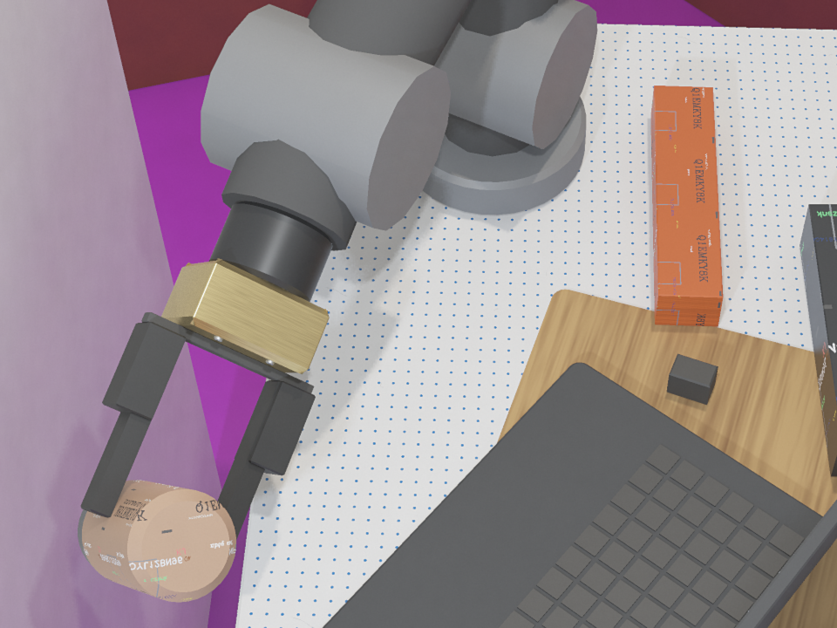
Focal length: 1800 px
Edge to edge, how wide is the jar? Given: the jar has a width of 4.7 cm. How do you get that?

Actual span ≈ 4.7 cm, as given
There's nothing to calculate: the width is 4.7 cm.
